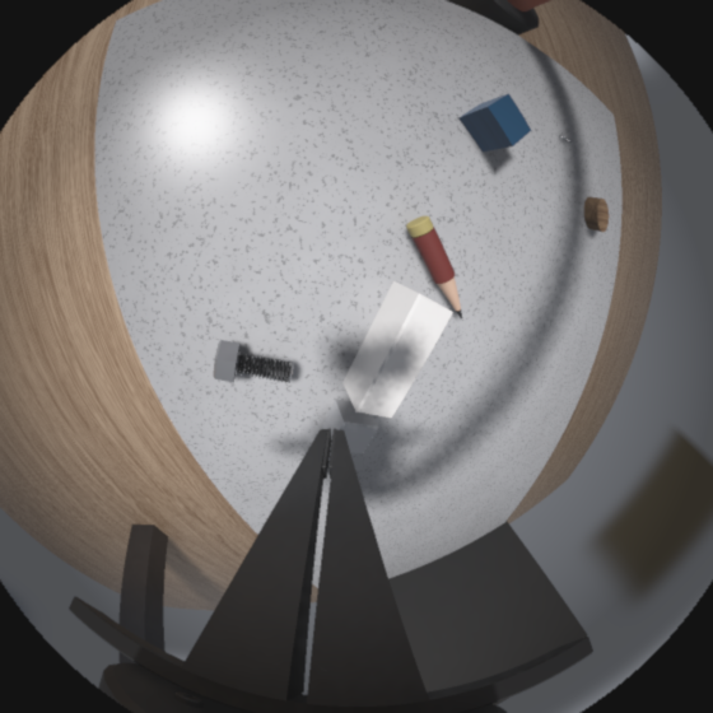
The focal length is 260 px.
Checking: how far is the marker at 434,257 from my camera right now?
16.1 cm
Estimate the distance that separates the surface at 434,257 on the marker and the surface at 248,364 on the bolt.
14 cm
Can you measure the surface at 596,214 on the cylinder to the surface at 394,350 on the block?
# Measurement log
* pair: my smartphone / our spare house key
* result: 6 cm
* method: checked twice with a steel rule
30.9 cm
